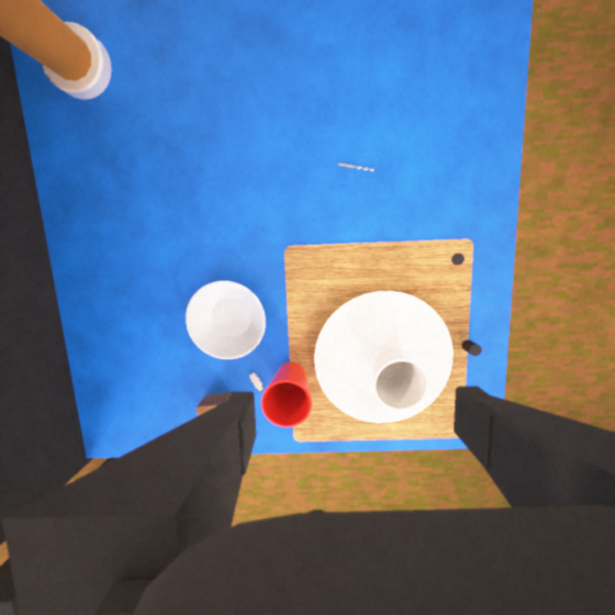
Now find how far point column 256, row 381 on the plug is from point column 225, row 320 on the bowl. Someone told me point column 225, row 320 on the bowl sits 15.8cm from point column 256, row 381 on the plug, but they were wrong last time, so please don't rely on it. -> 11.9cm.
